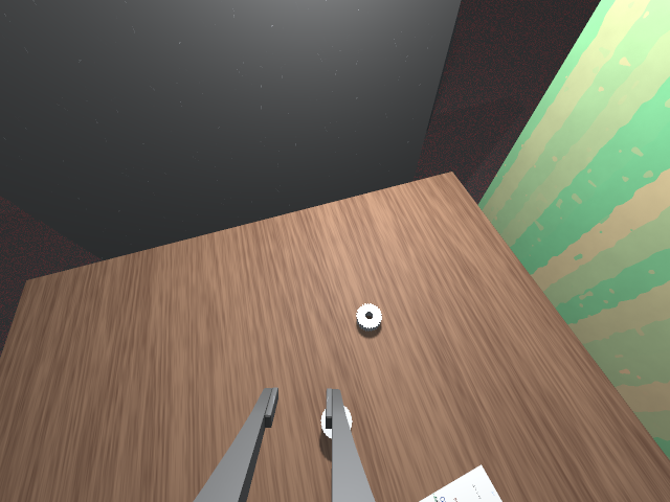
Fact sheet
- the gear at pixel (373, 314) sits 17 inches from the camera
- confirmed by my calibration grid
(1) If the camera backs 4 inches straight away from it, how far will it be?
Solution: 21 inches
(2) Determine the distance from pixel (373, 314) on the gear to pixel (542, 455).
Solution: approximately 10.7 inches
